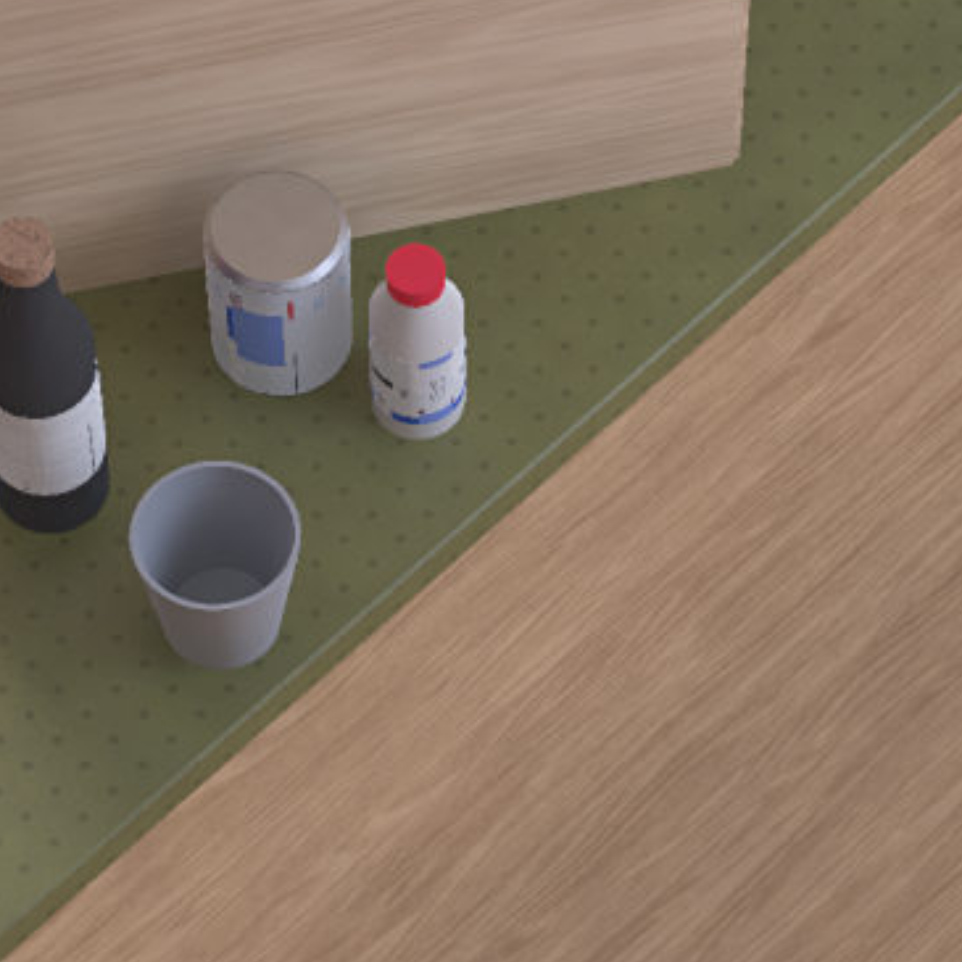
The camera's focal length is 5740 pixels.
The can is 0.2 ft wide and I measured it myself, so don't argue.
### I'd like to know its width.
0.2 ft.

